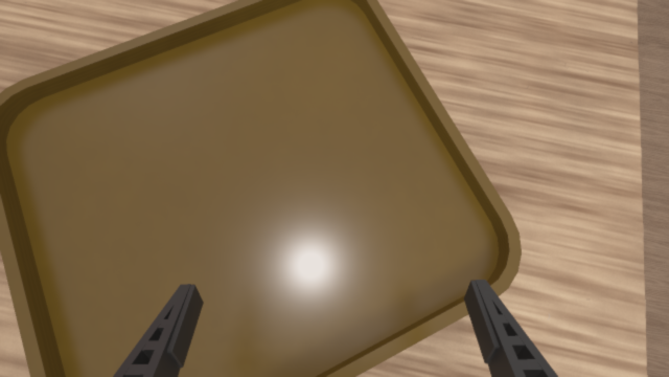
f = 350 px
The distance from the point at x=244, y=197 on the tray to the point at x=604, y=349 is 21.6 centimetres.
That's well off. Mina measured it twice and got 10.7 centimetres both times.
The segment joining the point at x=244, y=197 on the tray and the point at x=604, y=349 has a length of 10.7 centimetres.
